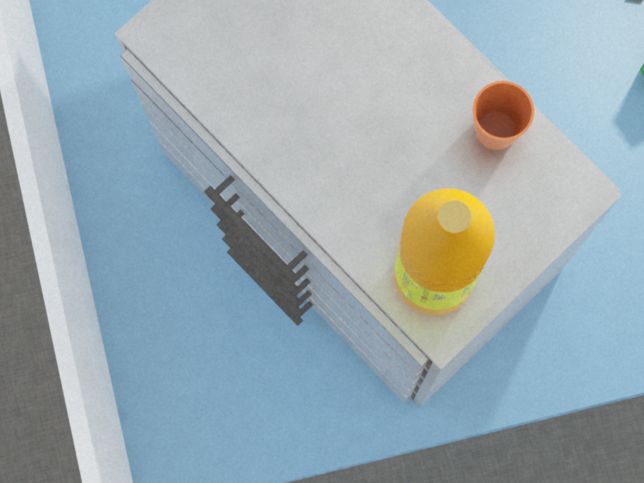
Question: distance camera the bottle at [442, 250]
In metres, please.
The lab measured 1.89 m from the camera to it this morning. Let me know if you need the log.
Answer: 1.89

